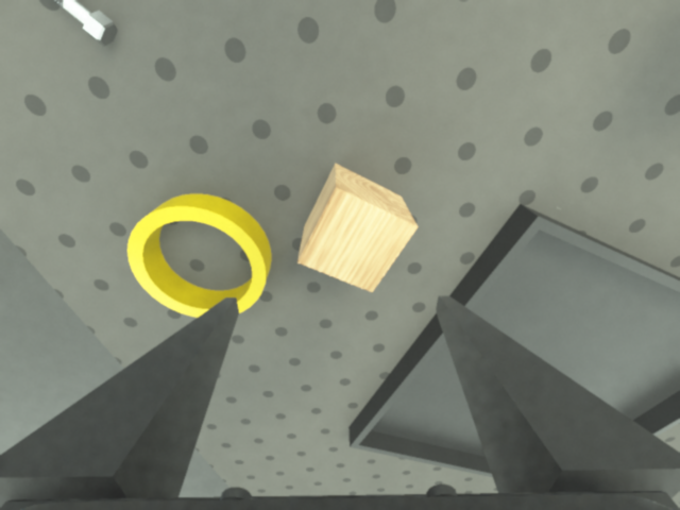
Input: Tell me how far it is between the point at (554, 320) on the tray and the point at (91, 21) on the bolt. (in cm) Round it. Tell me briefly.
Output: ~39 centimeters
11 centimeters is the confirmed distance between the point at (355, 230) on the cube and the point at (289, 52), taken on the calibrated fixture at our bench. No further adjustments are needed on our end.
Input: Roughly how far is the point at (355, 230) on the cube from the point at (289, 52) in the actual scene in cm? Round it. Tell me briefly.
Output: I get 11 centimeters.
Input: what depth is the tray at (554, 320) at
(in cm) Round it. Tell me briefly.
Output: 28 centimeters.
